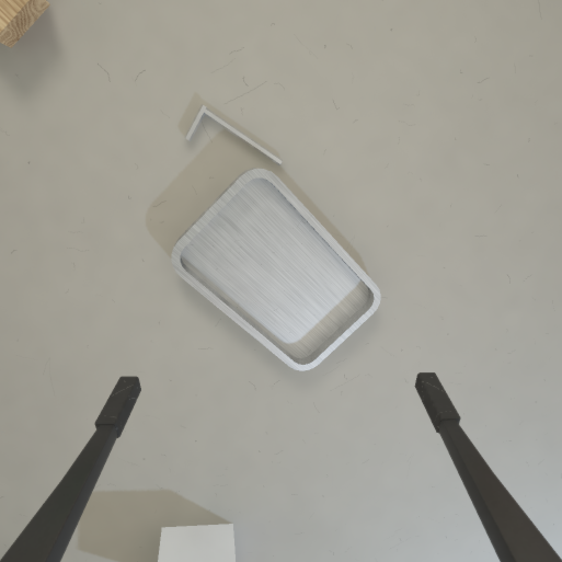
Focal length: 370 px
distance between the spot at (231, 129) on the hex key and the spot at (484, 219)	184 millimeters
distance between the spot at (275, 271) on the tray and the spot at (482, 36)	186 millimeters
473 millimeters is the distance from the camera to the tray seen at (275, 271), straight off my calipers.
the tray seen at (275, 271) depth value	473 millimeters
